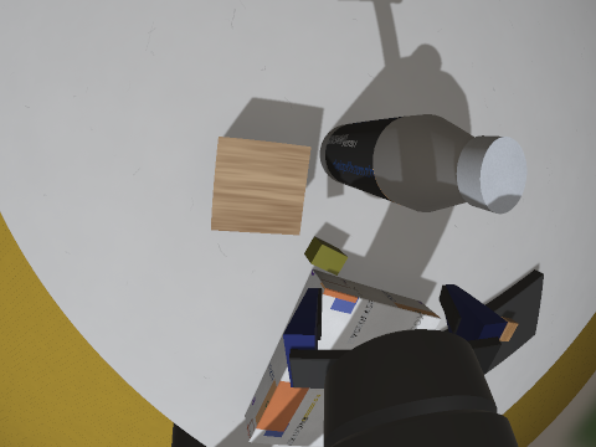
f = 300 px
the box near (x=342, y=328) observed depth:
24.2 centimetres
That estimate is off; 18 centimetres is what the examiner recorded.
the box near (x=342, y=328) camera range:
18 centimetres
